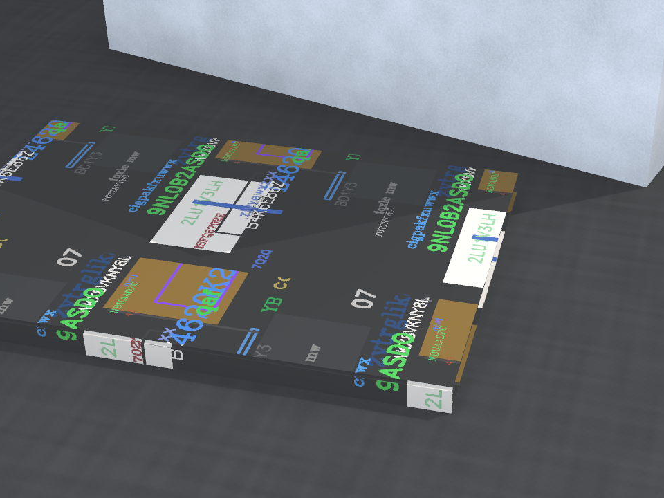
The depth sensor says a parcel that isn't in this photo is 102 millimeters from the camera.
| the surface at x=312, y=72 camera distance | 590 millimeters. |
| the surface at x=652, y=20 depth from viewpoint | 484 millimeters. |
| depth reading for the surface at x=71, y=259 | 465 millimeters. |
